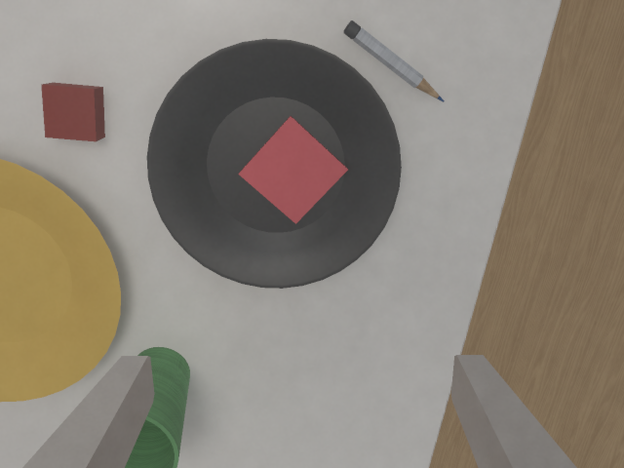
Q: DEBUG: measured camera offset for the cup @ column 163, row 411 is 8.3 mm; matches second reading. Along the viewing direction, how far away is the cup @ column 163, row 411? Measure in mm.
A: About 385 mm, going by the photo. Is 8.3 mm a typo?
